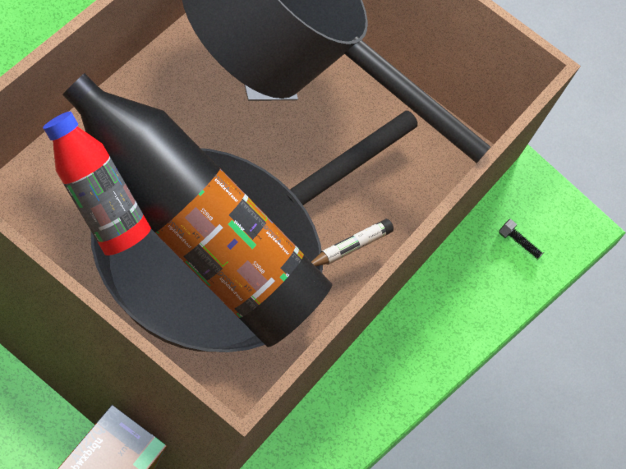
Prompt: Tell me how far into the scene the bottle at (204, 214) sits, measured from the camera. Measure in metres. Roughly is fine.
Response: 1.6m

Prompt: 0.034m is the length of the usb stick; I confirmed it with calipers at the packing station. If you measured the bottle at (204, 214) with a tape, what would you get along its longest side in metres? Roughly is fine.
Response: 0.3m

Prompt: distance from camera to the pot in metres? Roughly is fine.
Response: 1.7m

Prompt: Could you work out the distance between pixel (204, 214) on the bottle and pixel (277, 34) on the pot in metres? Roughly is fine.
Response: 0.2m

